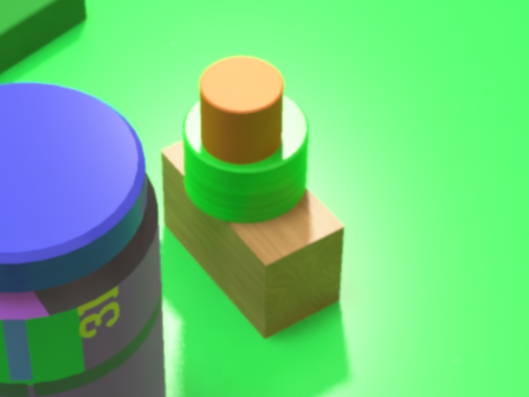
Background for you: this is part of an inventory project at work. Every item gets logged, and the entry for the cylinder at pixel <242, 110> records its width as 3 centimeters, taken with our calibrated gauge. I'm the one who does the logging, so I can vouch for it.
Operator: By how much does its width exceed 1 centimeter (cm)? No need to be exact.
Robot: 2 centimeters
